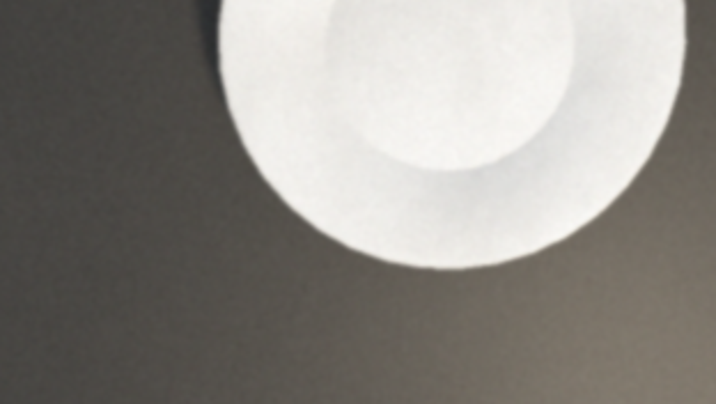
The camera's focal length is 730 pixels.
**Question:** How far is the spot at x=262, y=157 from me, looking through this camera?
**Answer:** 0.271 m.

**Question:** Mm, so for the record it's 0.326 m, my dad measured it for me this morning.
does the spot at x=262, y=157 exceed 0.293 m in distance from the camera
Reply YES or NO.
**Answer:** YES.

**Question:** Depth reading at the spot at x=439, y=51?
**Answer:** 0.32 m.

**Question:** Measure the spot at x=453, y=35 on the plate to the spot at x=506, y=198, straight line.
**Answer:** 0.078 m.

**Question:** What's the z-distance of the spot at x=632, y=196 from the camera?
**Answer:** 0.343 m.

